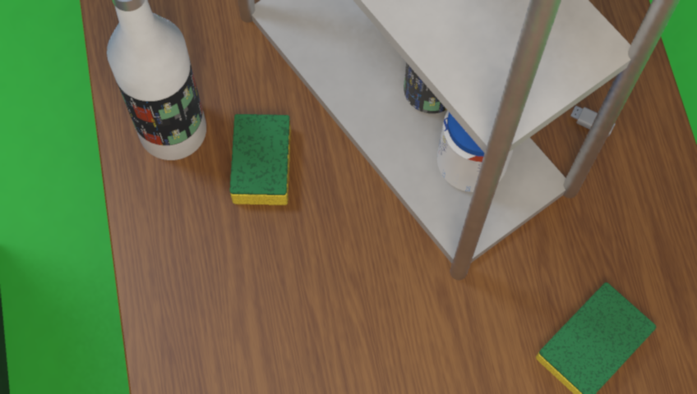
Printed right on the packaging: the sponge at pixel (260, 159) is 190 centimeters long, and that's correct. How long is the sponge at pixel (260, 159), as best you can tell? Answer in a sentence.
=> It looks closer to 9.8 centimeters, so I'd double-check that 190 centimeters.
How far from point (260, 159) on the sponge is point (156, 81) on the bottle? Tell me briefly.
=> About 17.7 centimeters, straight-line.
